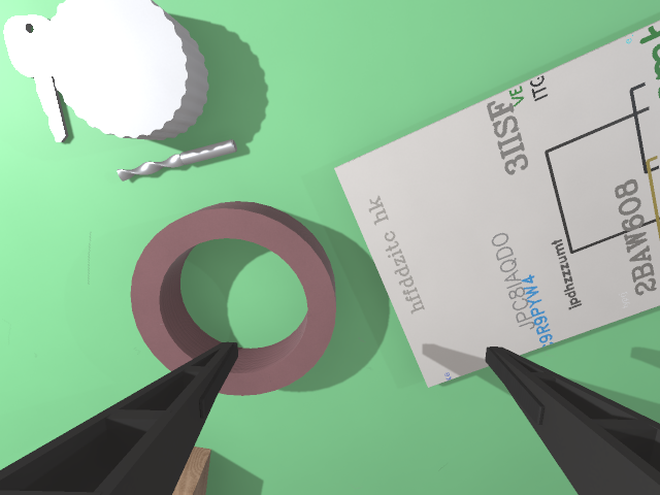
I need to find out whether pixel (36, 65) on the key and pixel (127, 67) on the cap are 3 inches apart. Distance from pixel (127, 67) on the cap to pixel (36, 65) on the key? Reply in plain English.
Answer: The Euclidean distance from pixel (36, 65) on the key to pixel (127, 67) on the cap measures 2.4 inches.
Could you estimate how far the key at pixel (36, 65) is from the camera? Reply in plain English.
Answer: The camera sees the key at pixel (36, 65) at a depth of 6.2 inches.
